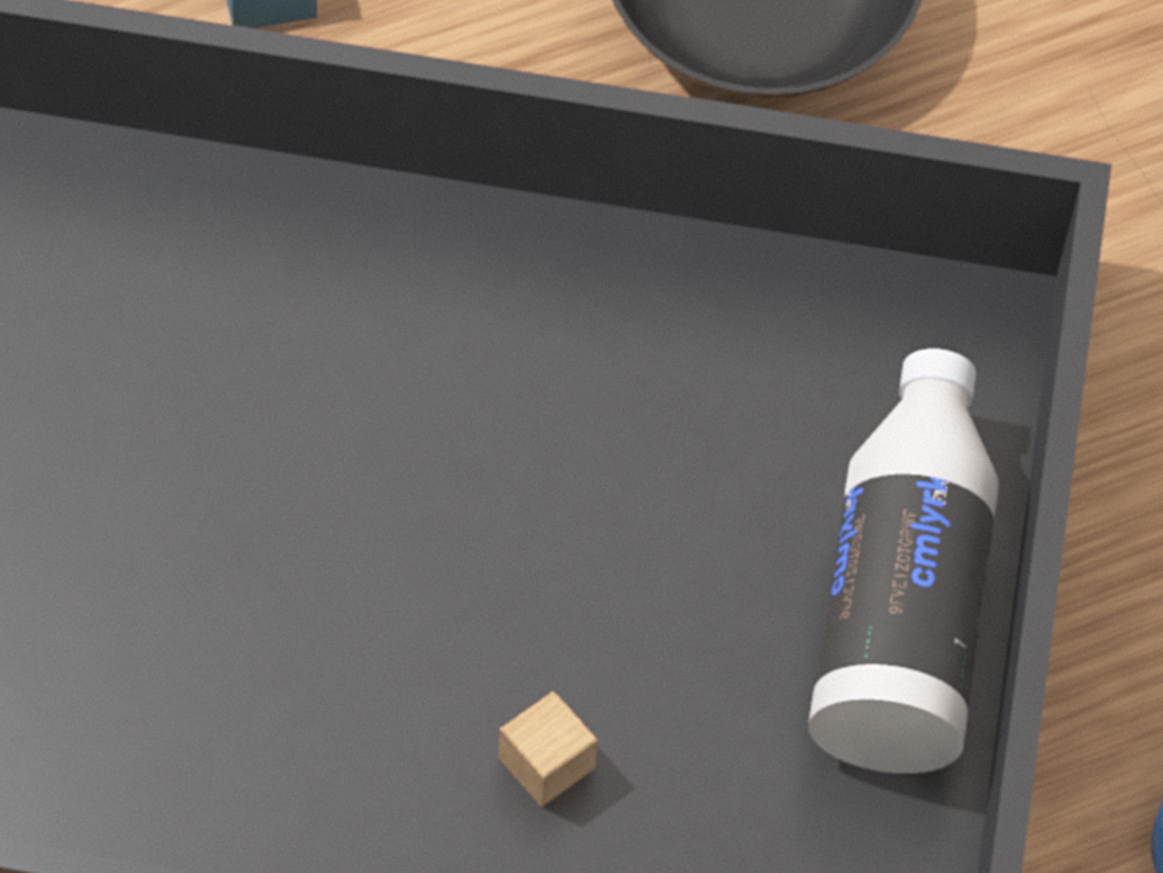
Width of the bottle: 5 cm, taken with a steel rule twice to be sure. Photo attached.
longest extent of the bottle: 15 cm
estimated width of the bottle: 5 cm
